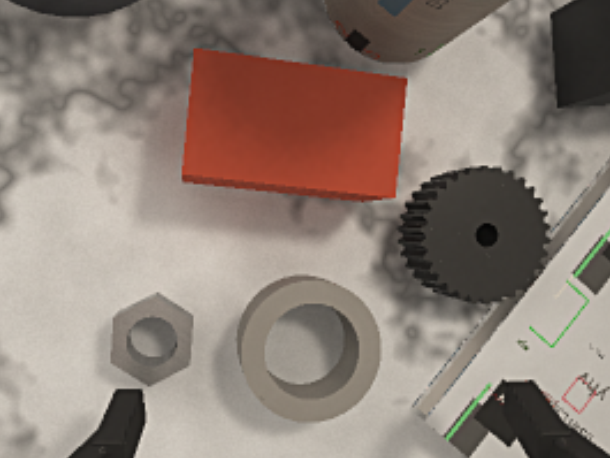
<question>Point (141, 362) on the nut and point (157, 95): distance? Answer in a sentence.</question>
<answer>The segment joining point (141, 362) on the nut and point (157, 95) has a length of 3.6 inches.</answer>
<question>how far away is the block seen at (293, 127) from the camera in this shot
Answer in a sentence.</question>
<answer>The z-distance from the camera to the block seen at (293, 127) is 6.9 inches.</answer>
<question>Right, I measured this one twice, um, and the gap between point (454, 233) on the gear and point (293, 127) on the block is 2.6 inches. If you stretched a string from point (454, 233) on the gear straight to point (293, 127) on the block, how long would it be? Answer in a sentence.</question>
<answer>Point (454, 233) on the gear and point (293, 127) on the block are 2.6 inches apart.</answer>
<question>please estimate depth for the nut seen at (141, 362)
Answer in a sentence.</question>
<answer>The range from the camera to the nut seen at (141, 362) is 7.4 inches.</answer>
